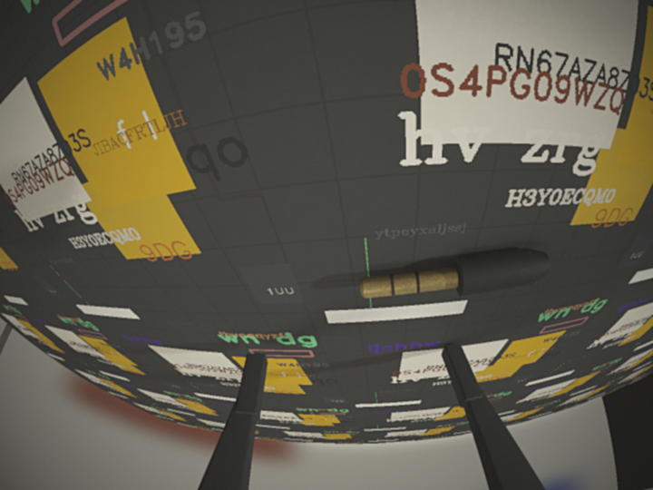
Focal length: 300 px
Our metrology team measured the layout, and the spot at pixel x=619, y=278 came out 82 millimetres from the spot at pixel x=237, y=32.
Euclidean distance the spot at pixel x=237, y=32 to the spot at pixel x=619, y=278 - 82 millimetres
